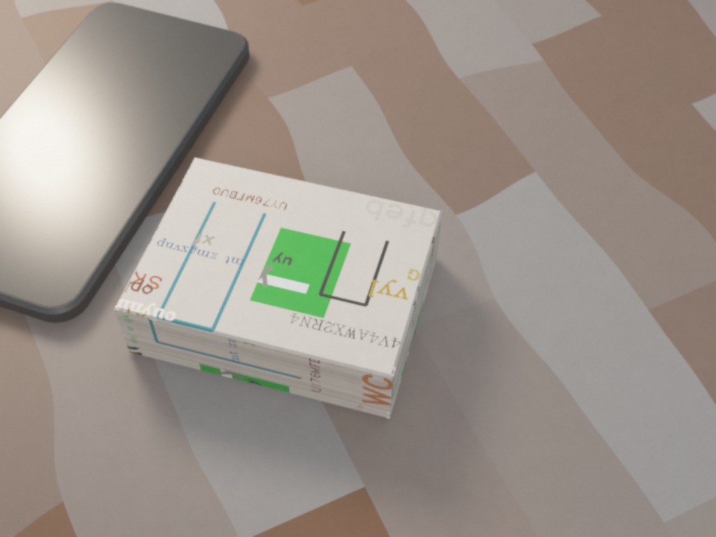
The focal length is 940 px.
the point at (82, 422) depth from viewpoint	29.1 cm
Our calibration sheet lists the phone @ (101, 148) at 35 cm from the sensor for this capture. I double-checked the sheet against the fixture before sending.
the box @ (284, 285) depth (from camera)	29.1 cm
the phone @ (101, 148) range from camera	35 cm
